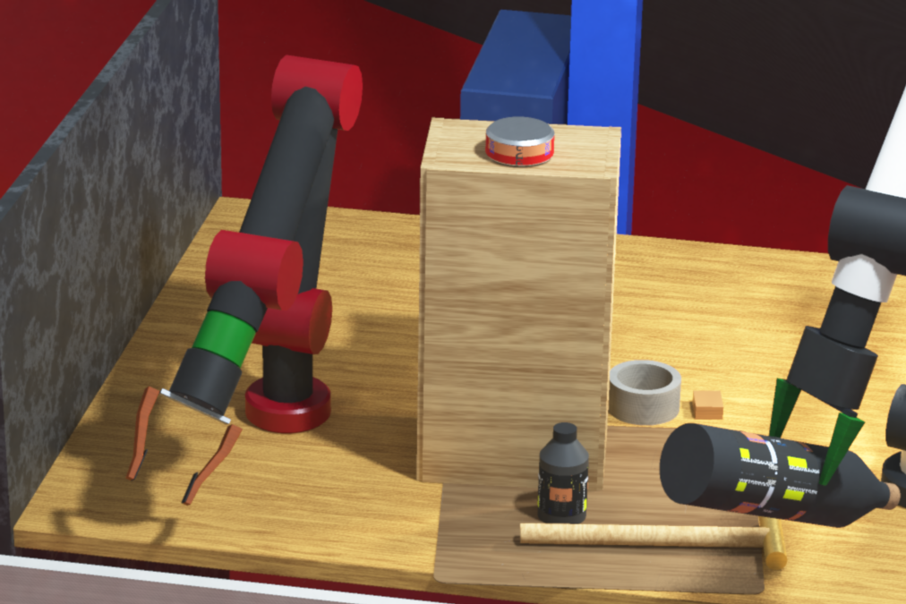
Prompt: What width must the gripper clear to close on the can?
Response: 0.08 meters

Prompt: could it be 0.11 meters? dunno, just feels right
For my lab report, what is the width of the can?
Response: 0.08 meters

